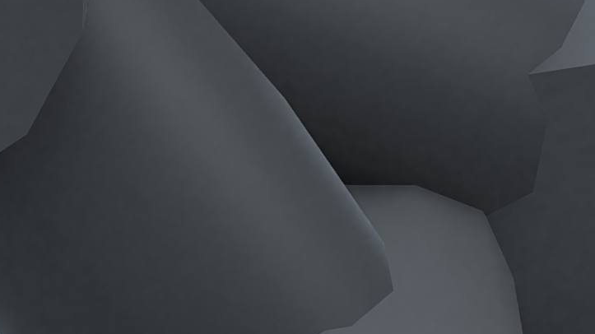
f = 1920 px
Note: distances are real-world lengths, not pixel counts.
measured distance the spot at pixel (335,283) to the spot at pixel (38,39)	0.099 metres
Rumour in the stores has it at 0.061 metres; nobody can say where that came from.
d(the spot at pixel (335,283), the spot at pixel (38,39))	0.099 metres
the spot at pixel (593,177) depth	0.469 metres
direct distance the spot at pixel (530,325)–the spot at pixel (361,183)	0.074 metres
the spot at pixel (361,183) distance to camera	0.447 metres
